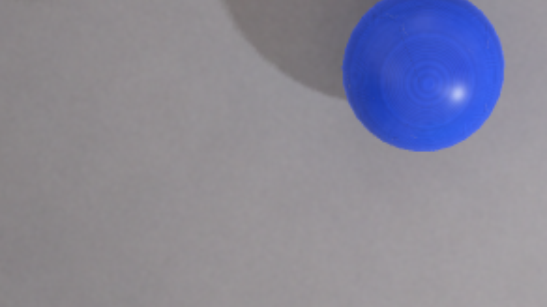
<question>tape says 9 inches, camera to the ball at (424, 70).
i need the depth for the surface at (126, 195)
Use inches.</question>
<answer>~13 inches</answer>
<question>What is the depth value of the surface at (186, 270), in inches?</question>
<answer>~13 inches</answer>
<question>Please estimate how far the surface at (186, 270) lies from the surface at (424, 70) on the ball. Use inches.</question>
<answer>~7 inches</answer>
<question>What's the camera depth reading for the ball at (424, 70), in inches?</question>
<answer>9 inches</answer>
